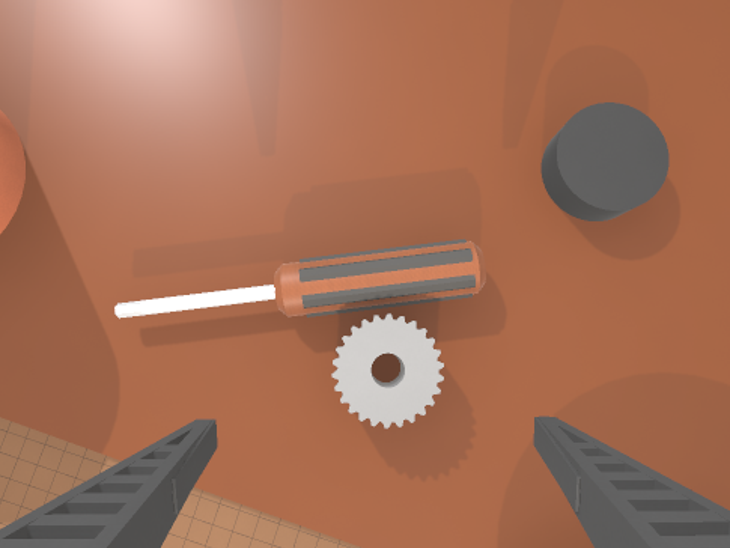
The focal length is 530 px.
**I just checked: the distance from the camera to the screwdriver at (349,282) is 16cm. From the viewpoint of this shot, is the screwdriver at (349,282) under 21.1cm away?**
yes

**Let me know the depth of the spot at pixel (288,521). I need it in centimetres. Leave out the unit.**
17

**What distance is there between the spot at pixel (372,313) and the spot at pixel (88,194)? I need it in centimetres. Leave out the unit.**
10.6

